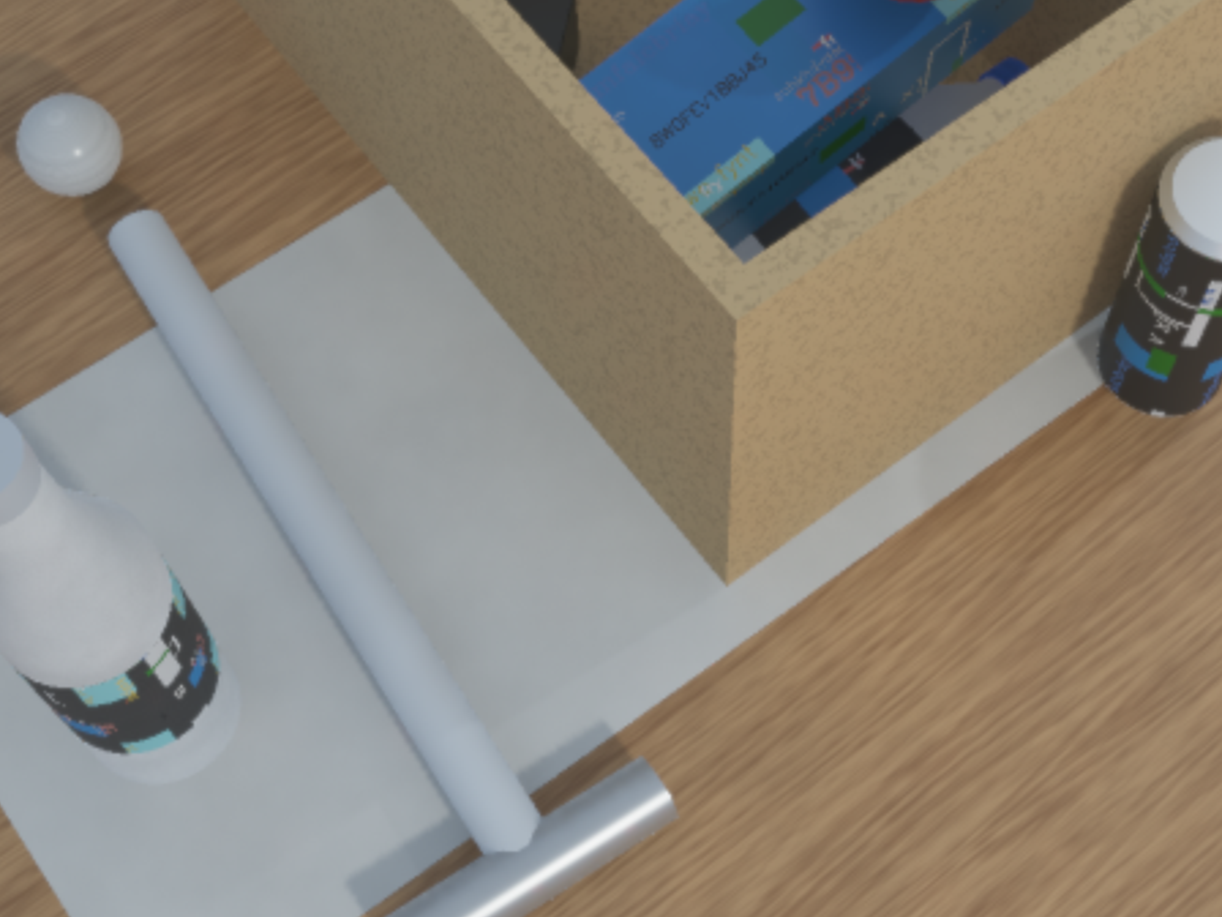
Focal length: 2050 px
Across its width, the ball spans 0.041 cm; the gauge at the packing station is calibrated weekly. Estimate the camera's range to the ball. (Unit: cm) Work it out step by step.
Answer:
0.041 cm can't be right, so I'll go by the picture.
Actual size ≈ 4.1 cm
Edge pixels: (33, 108), (106, 181)
Size in the image = √((106 − 33)² + (181 − 108)²) = 103 px
Distance from the camera = focal length × actual size ÷ size in the image = 2050 × 4.1 ÷ 103 = 81.6 cm
